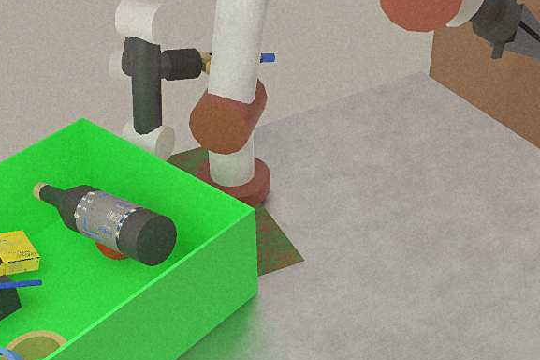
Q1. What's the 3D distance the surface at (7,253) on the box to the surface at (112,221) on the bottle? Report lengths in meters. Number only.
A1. 0.214

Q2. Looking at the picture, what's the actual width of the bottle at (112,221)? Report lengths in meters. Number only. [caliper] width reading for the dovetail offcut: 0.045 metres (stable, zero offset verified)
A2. 0.071

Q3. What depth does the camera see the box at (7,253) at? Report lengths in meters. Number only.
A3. 1.297

